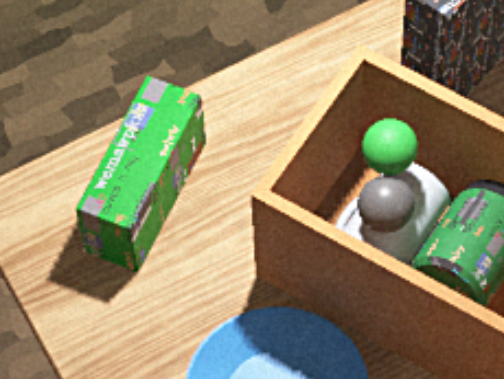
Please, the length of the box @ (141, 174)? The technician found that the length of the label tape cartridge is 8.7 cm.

roughly 19 cm

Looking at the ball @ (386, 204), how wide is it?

roughly 5 cm

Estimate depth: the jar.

roughly 199 cm

